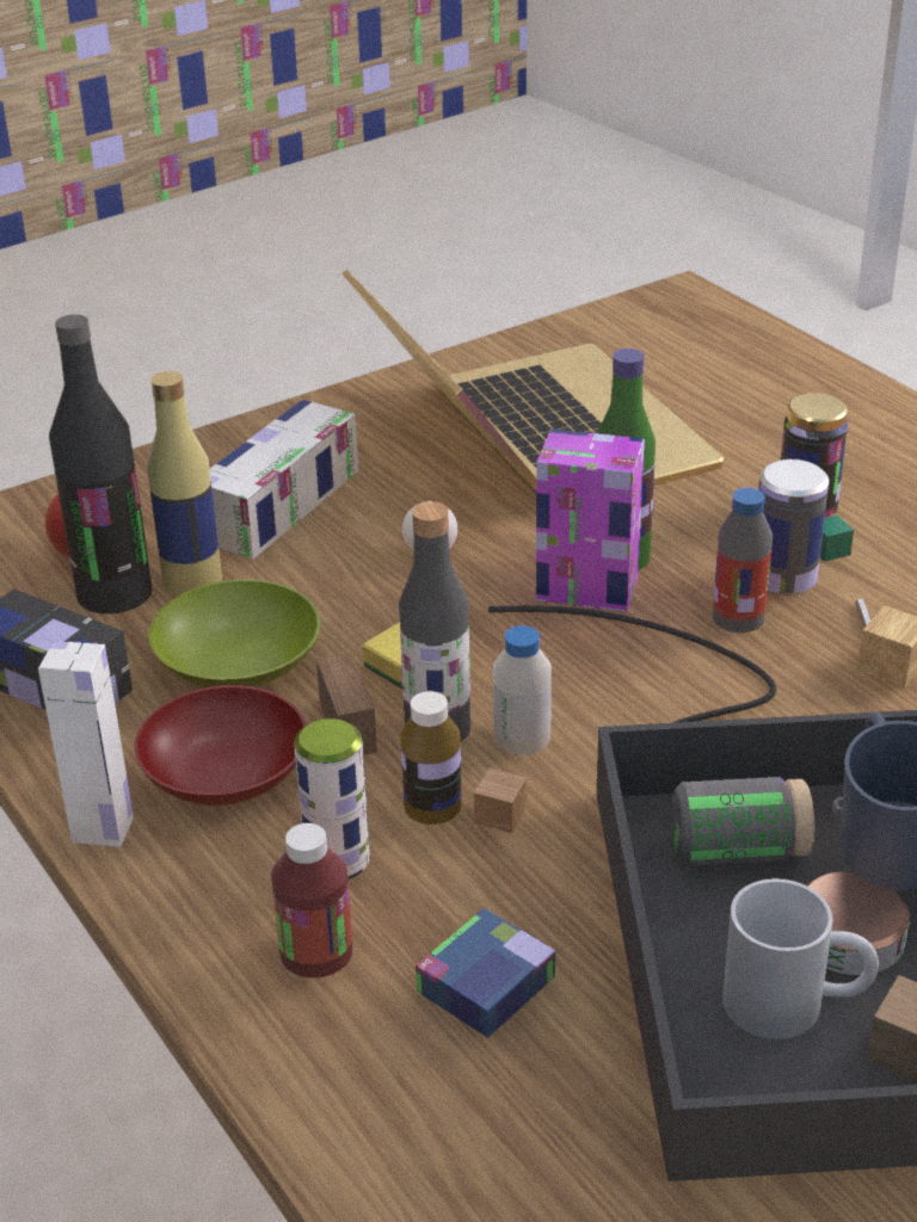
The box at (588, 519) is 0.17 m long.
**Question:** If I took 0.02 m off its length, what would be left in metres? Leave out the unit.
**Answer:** 0.15

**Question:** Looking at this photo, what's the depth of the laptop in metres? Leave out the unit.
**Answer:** 2.06

